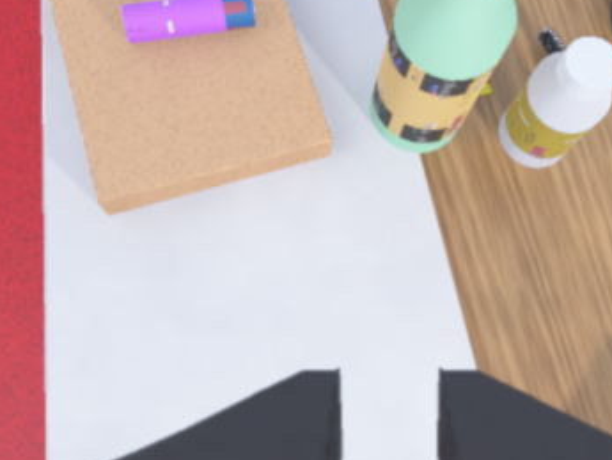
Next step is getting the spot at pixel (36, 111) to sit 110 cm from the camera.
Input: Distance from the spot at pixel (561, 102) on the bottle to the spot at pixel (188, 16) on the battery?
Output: 20.6 cm
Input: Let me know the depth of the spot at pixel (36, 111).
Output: 130 cm
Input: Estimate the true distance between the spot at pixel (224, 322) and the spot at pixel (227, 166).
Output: 8.4 cm
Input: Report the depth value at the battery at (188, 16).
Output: 39.8 cm
